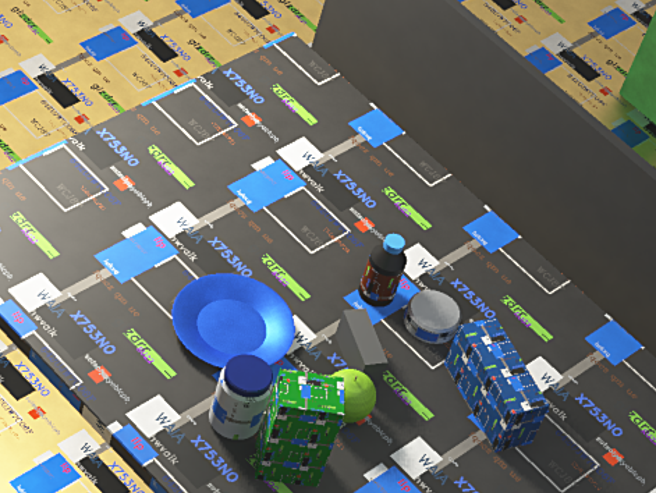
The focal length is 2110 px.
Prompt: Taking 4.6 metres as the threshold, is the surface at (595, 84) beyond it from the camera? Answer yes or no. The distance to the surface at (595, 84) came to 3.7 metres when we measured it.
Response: no

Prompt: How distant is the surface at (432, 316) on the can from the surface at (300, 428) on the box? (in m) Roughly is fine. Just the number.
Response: 0.3

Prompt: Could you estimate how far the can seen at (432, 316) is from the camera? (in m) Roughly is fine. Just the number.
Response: 2.4

